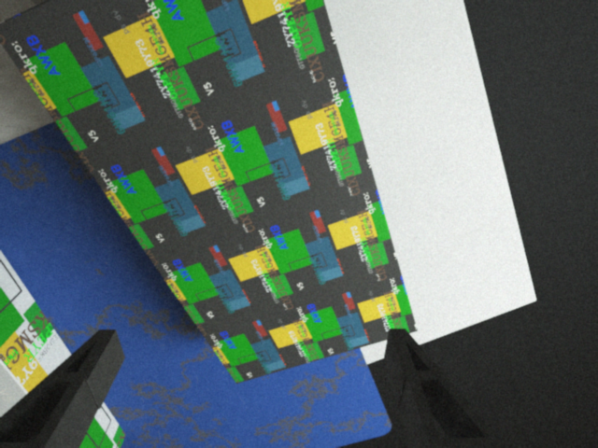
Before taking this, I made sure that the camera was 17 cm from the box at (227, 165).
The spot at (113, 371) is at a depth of 12 cm.
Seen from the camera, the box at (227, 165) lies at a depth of 17 cm.
